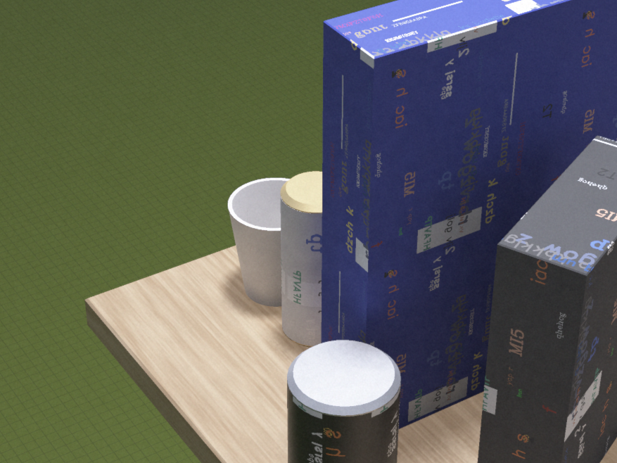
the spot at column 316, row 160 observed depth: 3142 mm
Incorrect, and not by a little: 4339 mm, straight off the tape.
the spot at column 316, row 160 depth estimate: 4339 mm
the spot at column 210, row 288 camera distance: 1674 mm
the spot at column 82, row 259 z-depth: 3936 mm
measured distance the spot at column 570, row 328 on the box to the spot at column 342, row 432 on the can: 222 mm
